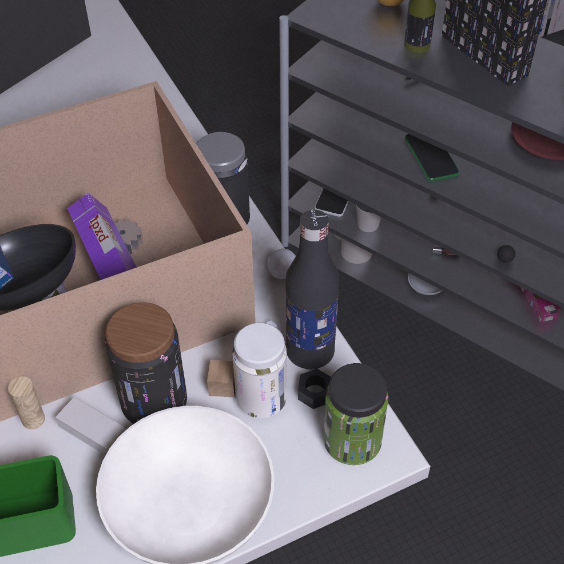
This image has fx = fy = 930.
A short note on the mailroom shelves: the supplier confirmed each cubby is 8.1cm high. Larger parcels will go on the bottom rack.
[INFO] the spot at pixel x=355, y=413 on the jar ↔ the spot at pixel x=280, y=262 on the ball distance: 29.2cm
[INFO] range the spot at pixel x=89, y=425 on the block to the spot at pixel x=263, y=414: 19.9cm
